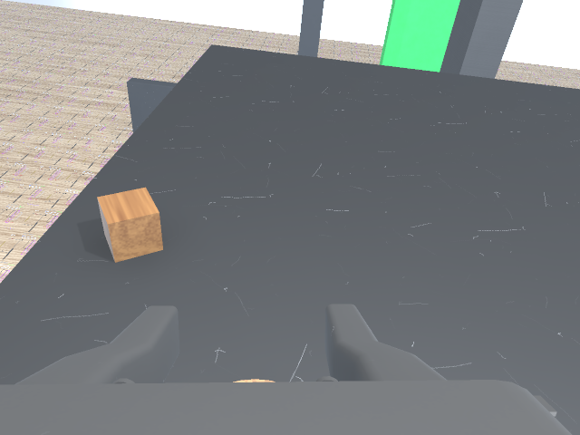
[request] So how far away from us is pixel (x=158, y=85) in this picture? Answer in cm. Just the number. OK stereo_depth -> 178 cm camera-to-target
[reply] 178
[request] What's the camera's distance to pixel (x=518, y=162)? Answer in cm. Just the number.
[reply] 50.2
